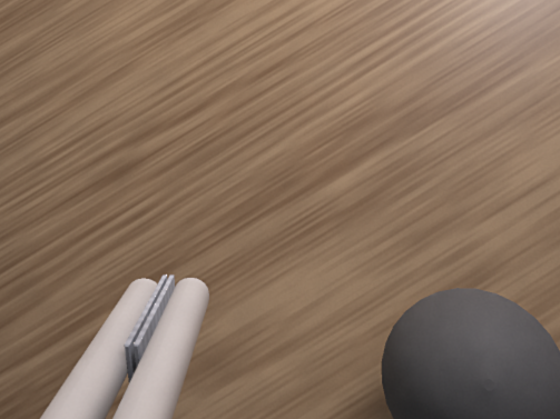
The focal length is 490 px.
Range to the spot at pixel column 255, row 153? 22.4 centimetres
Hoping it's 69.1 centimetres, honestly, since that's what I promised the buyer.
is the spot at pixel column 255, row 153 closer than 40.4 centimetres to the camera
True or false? True
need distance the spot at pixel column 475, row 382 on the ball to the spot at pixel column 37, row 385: 18 centimetres
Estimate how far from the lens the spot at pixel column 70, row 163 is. 24.1 centimetres
